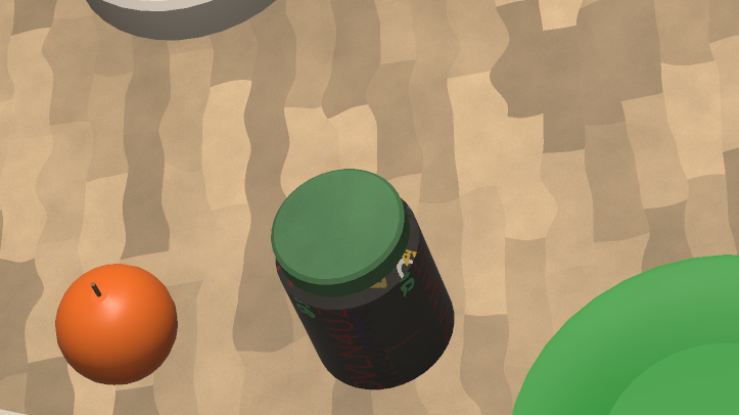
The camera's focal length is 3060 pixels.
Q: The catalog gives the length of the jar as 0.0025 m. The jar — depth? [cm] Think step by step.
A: 0.0025 m can't be right, so I'll go by the picture.
Actual size ≈ 11.6 cm
Edges: (315, 177), (408, 381)
Size in the image = √((408 - 315)² + (381 - 177)²) = 224 px
Depth = focal length × actual size / size in the image = 3060 × 11.6 / 224 = 158.5 cm
